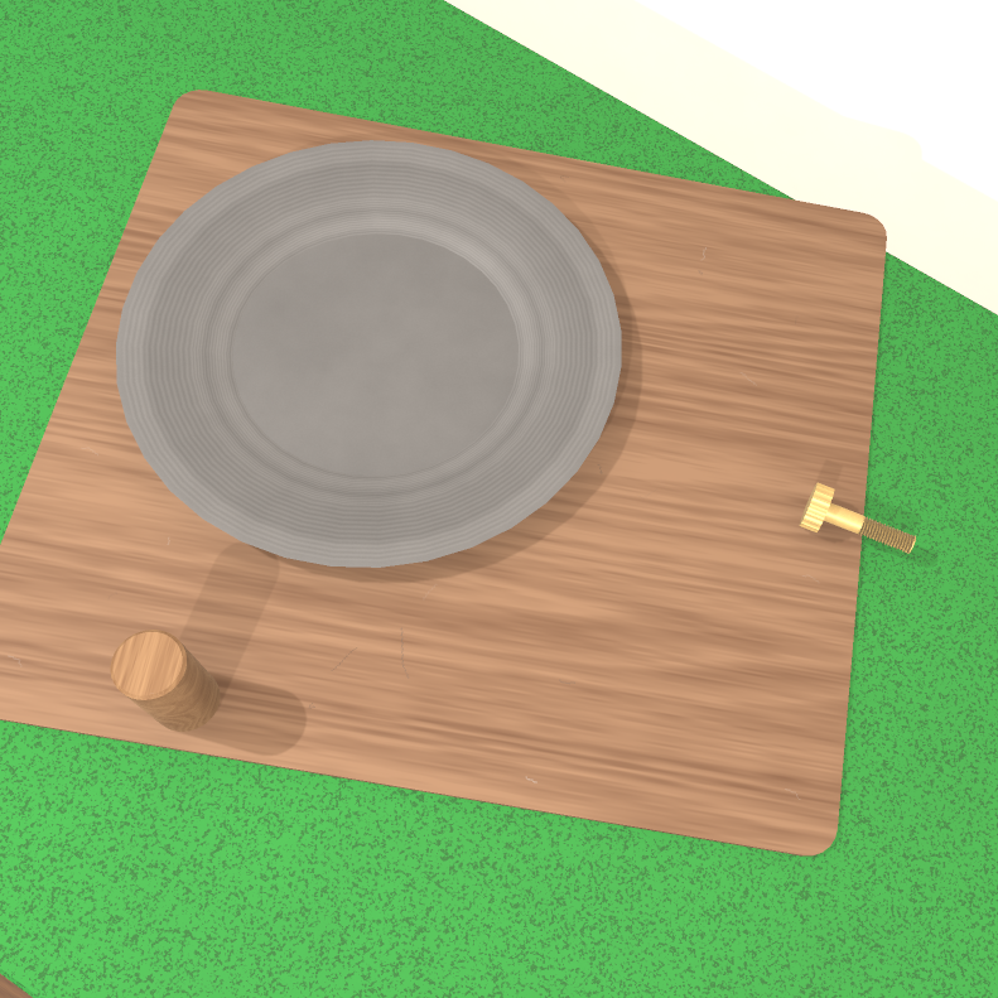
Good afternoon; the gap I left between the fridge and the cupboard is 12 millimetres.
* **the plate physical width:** 253 millimetres
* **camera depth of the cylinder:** 464 millimetres
